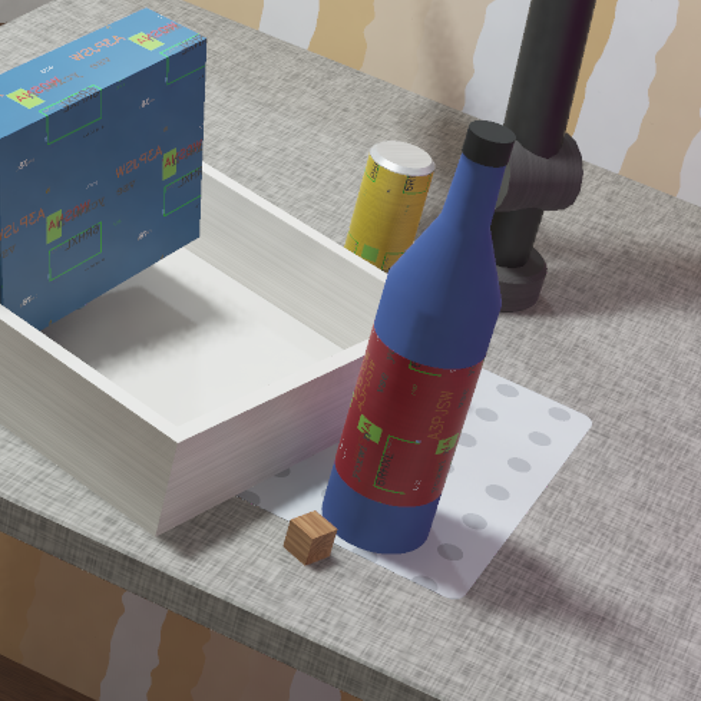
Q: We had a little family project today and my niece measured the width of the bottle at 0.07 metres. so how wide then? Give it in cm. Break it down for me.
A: Real size = 7.0 cm (as stated)
There's nothing to calculate: the width is 7.0 cm.
